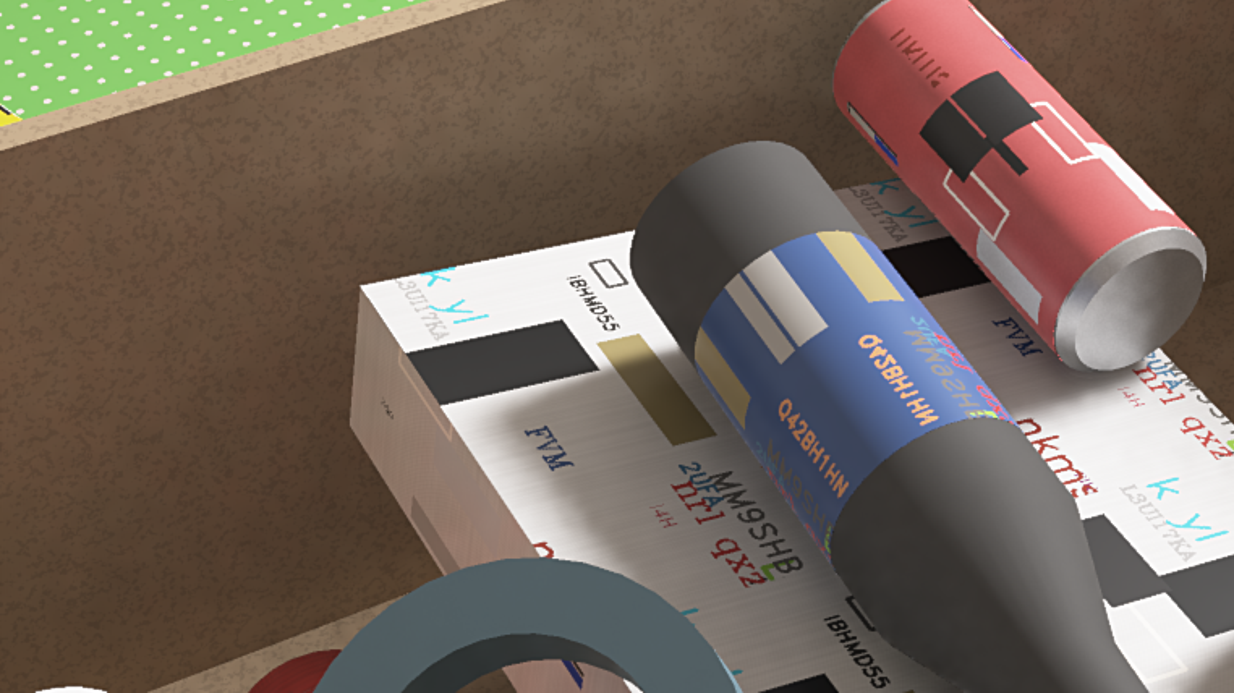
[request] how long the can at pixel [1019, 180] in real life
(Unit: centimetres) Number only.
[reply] 13.9
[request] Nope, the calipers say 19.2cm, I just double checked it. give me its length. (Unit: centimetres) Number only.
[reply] 19.2
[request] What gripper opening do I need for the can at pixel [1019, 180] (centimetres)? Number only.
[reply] 7.2
